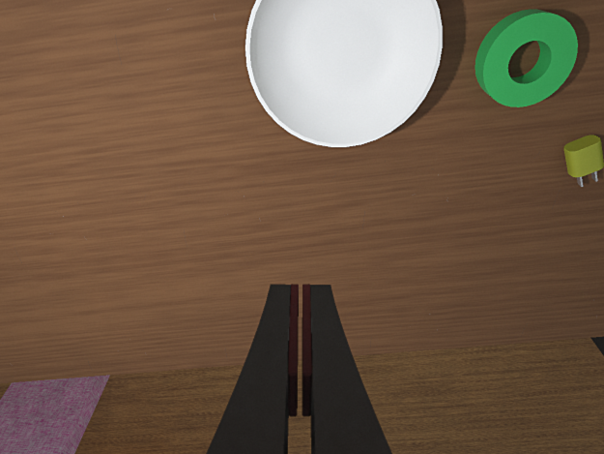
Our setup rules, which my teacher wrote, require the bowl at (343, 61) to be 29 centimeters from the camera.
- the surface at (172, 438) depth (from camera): 196 centimeters
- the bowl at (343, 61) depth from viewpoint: 34 centimeters
